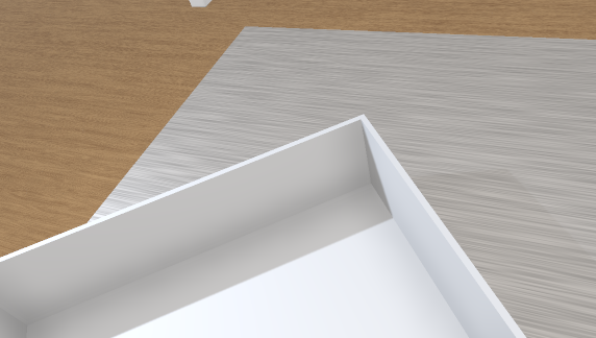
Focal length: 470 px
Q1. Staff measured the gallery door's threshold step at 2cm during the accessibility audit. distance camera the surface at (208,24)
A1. Roughly 263.1cm.

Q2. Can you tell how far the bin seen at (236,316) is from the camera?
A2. The depth is 35.4cm.

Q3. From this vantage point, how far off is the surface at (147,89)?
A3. It's roughly 231cm from the lens.

